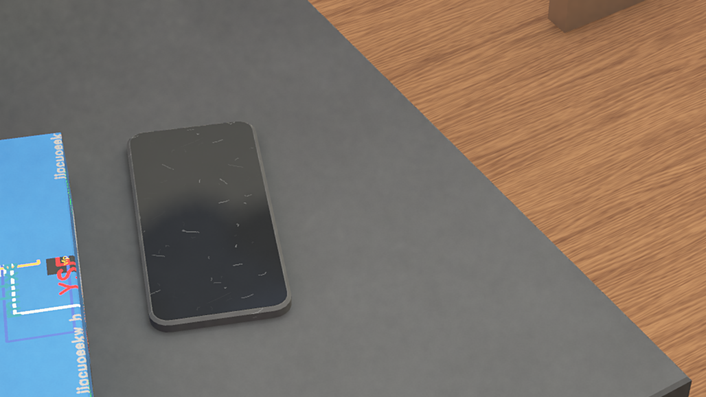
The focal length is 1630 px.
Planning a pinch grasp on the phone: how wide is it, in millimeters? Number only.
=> 71
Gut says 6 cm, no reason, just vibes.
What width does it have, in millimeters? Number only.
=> 71
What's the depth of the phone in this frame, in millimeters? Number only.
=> 841
